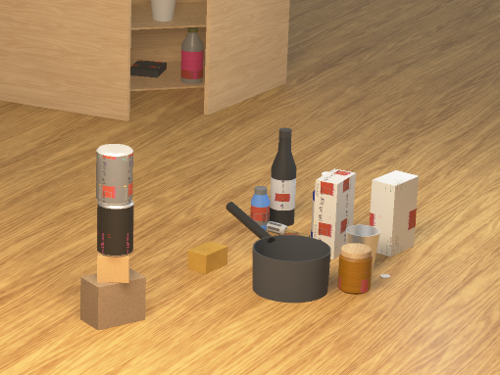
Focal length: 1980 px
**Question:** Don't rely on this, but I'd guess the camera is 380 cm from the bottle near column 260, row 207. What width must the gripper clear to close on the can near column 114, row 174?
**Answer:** 7 cm

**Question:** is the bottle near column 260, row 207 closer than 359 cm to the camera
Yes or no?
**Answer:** No

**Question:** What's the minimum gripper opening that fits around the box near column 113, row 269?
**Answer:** 6 cm

